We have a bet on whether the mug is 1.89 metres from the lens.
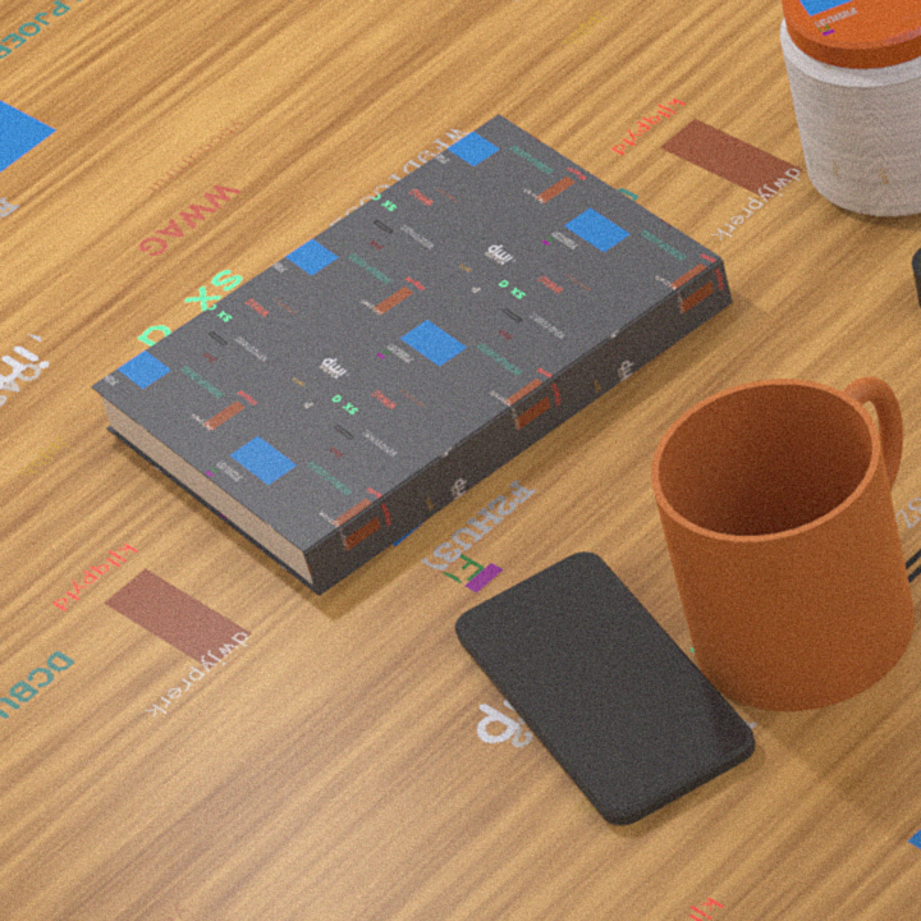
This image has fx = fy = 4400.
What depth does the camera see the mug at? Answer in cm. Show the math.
True size ≈ 13.2 cm
Edges: (772, 379), (792, 711)
Apparent size = sqrt((792 - 772)^2 + (711 - 379)^2) = 333 px
Depth = focal length * true size / apparent size = 4400 * 13.2 / 333 = 174.4 cm
